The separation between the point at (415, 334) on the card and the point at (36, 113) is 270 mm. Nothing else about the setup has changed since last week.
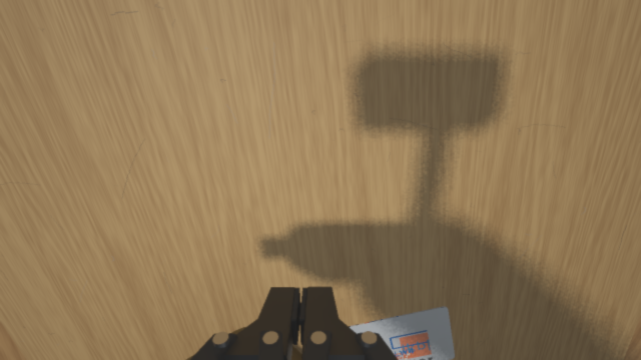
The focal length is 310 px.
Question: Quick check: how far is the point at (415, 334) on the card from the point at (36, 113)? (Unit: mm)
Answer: 270 mm

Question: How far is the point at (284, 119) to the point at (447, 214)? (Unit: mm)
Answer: 112 mm

